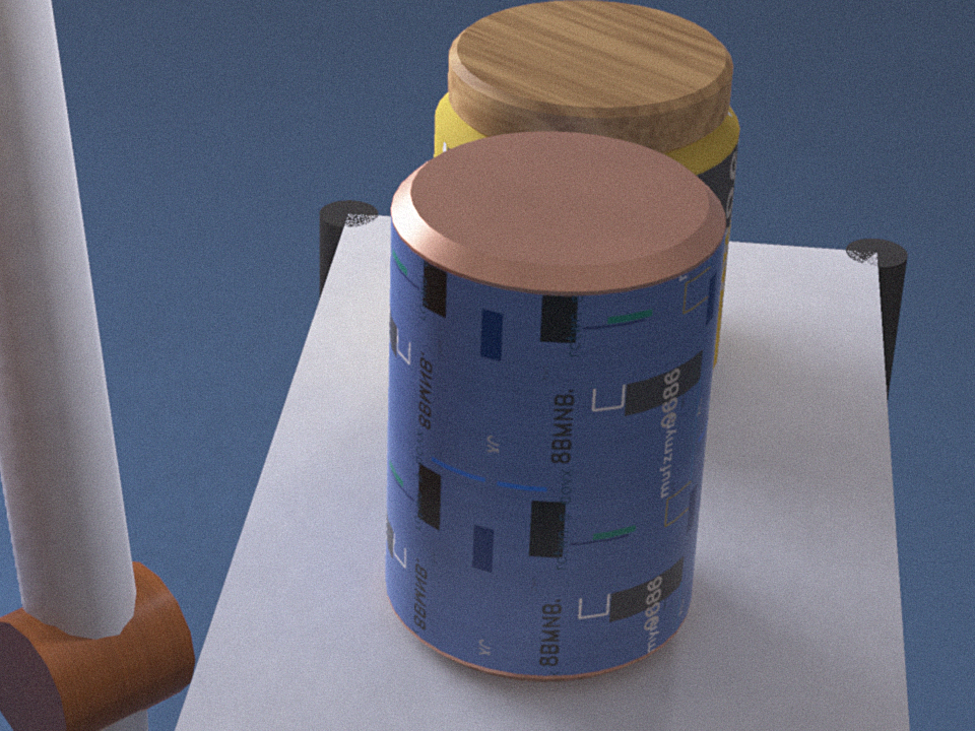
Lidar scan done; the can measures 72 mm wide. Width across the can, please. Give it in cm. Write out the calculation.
Physical size = 7.2 cm (as stated)
No estimate is needed, so the answer is 7.2 cm.
